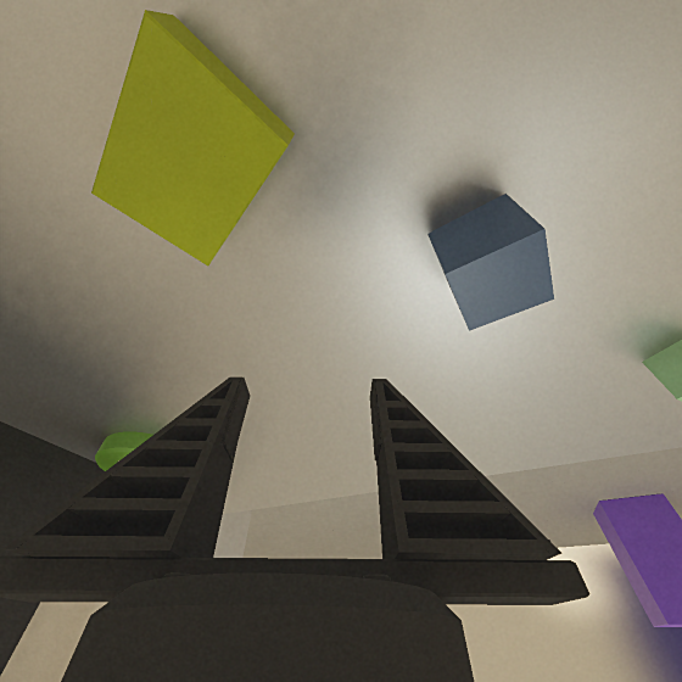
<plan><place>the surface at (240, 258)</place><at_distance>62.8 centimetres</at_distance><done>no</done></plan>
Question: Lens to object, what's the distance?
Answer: Close to 16.9 centimetres.

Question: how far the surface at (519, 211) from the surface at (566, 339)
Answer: Somewhere around 12.8 centimetres.

